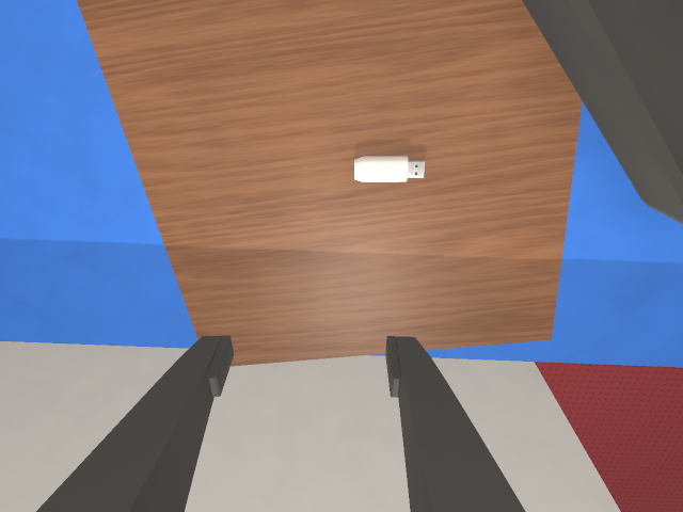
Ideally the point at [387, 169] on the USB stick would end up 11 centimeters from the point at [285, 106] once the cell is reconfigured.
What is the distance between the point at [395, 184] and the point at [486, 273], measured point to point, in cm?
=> 10.8
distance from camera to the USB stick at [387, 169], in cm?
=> 28.6
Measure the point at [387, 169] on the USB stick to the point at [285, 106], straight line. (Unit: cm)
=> 8.2
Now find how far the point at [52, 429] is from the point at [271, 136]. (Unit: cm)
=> 70.3
